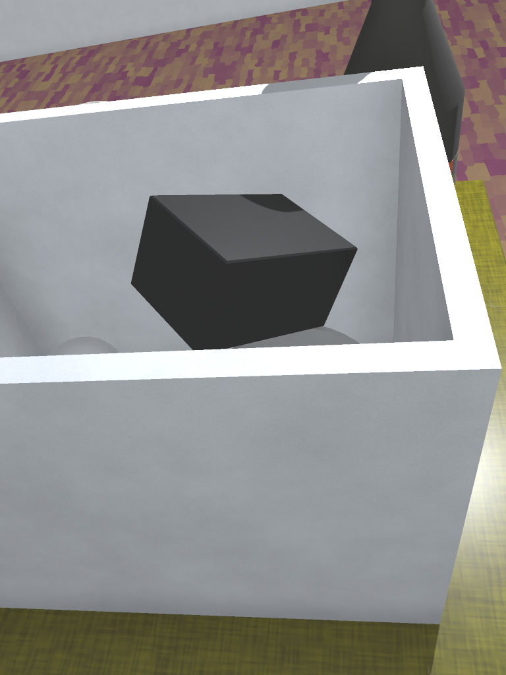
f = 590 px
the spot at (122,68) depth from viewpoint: 316.6 cm.
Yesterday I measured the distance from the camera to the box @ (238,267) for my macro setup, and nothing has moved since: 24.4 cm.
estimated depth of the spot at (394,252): 37.6 cm.
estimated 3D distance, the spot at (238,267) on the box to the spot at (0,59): 392.8 cm.
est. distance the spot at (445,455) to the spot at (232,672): 20.4 cm.
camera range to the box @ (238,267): 24.4 cm.
